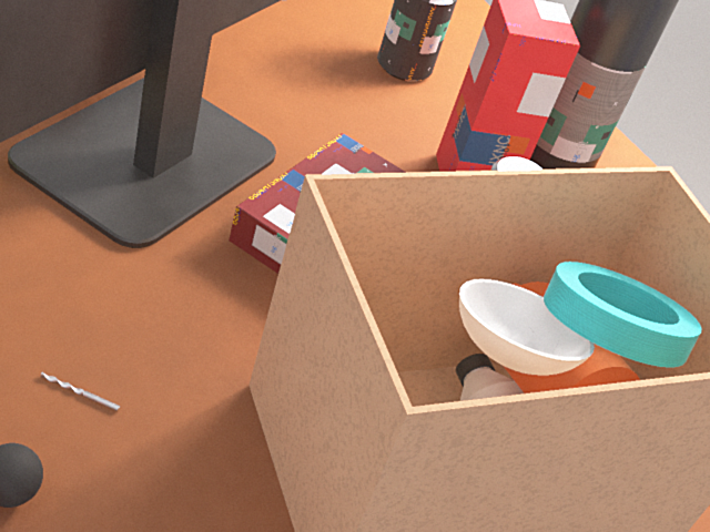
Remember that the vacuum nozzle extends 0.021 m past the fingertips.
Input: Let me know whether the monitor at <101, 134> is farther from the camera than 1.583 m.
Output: nope
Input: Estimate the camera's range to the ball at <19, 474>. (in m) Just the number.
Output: 0.702
